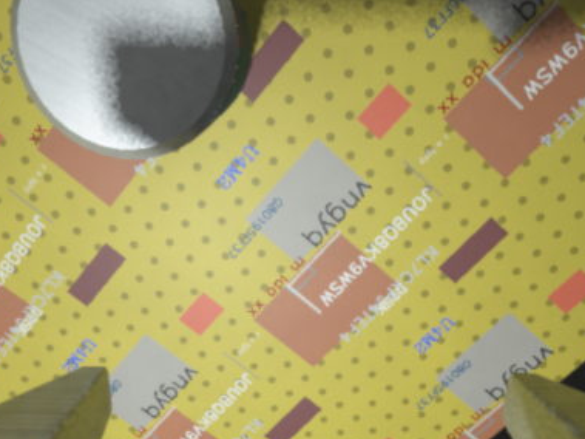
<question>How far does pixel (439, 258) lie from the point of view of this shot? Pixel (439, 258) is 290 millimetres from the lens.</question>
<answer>290 millimetres</answer>
